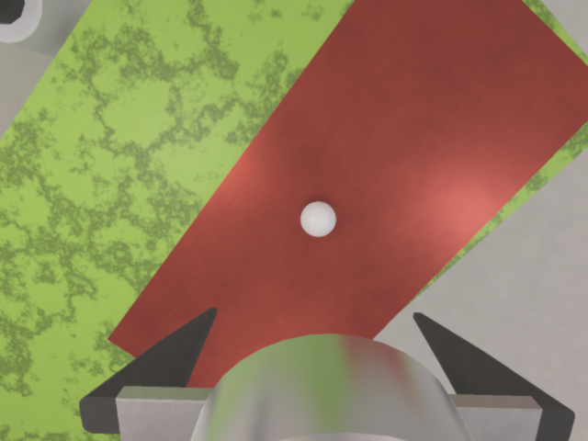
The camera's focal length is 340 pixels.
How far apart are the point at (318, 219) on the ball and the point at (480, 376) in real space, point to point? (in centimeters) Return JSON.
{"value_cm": 28}

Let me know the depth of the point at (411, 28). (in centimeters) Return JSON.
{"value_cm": 37.6}

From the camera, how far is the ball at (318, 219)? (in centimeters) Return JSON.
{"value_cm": 39.2}

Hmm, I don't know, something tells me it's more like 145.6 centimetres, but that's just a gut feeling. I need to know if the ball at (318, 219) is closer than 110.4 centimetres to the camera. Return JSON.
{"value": true}

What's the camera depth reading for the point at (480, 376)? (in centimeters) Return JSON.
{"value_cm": 12}

